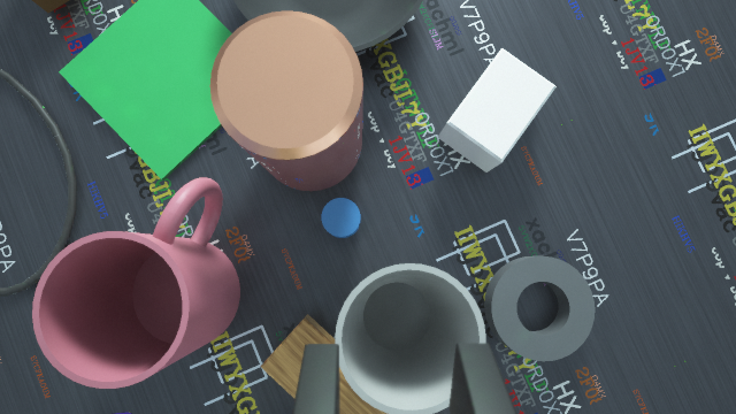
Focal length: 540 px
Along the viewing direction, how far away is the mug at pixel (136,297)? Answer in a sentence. The distance between the lens and the mug at pixel (136,297) is 33.9 cm.
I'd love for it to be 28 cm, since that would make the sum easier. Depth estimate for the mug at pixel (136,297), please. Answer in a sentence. Measured from the camera, the mug at pixel (136,297) is 33.9 cm away.
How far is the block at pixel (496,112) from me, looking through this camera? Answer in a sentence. The block at pixel (496,112) has a depth from the camera of 31.4 cm.
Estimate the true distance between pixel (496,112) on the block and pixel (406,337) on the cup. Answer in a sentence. The segment joining pixel (496,112) on the block and pixel (406,337) on the cup has a length of 14.7 cm.
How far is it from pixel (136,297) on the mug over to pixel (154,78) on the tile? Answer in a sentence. From pixel (136,297) on the mug to pixel (154,78) on the tile it is 13.9 cm.
